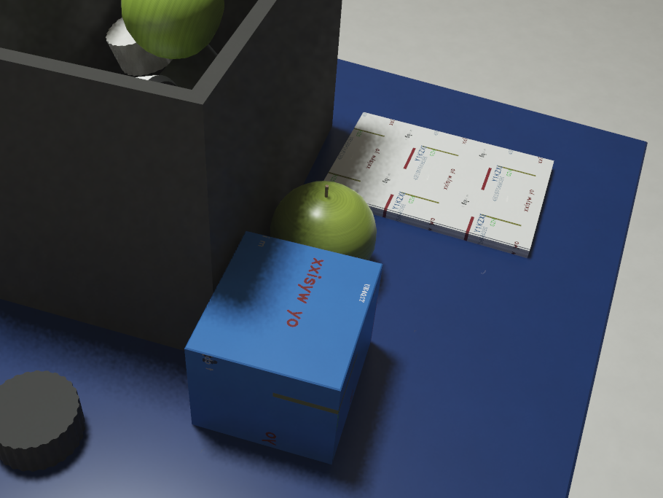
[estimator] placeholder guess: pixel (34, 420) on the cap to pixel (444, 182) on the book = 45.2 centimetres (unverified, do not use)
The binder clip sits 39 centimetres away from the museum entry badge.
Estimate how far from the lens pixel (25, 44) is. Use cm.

About 59.6 centimetres.

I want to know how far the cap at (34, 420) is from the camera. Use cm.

About 51.5 centimetres.

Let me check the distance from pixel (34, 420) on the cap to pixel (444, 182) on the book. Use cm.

About 39.8 centimetres.

